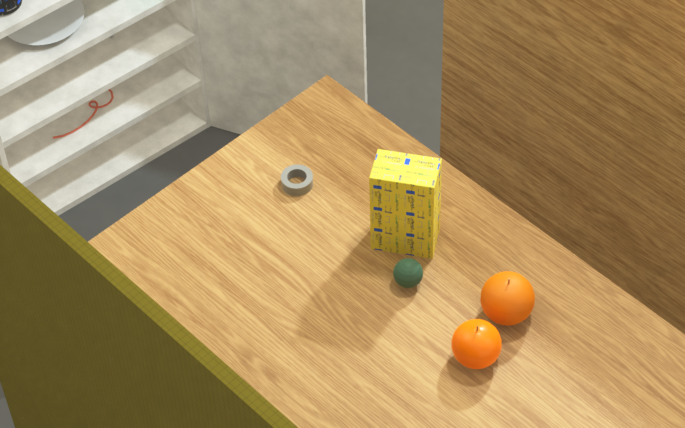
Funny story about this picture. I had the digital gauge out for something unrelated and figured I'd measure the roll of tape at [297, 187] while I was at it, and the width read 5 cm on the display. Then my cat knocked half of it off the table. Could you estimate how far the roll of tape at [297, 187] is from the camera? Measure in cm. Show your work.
Actual span ≈ 5.0 cm (from the question)
Opposite edges: (281, 181), (312, 179)
Apparent span = √((312 − 281)² + (181 − 179)²) = 31 px
Focal length ≈ 1690 px
Depth = focal length × actual span / apparent span = 1690 × 5.0 / 31 = 272.6 cm
